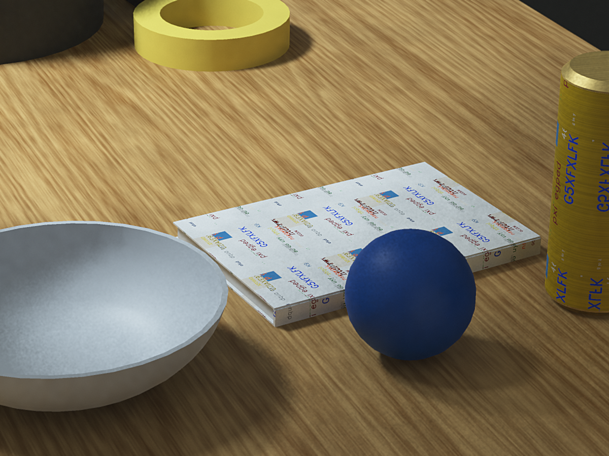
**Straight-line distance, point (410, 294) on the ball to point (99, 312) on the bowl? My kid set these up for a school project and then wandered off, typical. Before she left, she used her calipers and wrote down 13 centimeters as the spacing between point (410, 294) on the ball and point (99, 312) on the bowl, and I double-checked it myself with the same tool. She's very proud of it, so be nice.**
13 centimeters

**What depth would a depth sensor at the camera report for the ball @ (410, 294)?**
66.5 centimeters

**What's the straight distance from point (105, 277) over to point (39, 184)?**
12.6 centimeters

